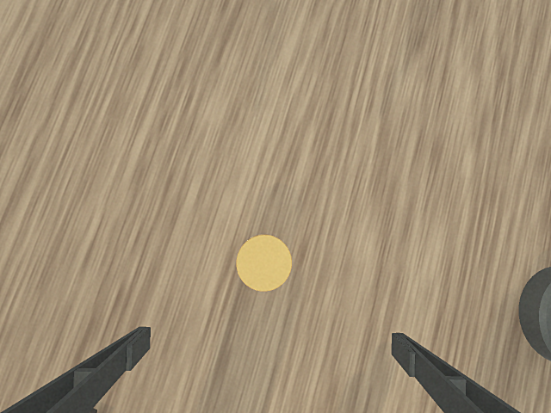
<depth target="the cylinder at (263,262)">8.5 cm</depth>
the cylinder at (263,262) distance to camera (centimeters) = 8.5
